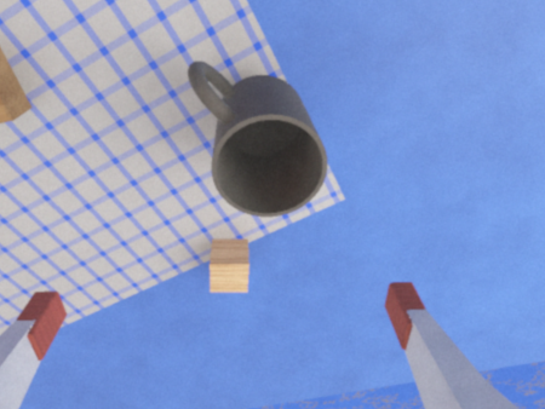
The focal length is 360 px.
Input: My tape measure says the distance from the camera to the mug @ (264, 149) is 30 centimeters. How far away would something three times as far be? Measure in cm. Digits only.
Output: 90
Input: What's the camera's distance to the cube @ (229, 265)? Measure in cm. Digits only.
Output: 32.8
